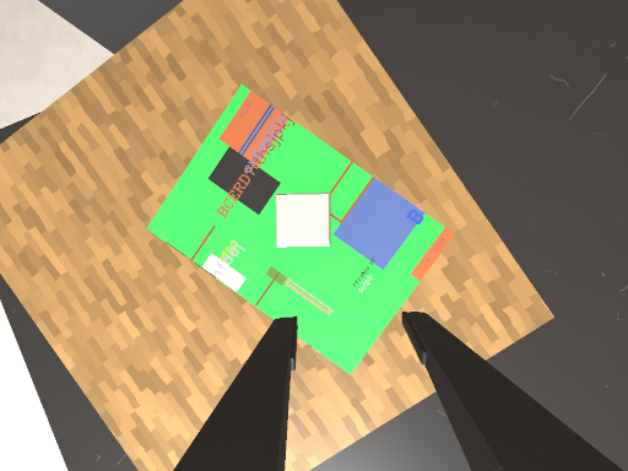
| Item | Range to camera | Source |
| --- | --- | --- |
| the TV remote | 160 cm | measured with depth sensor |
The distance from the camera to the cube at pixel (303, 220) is 27.8 cm.
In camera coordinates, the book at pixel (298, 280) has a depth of 32.1 cm.
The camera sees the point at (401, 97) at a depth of 33 cm.
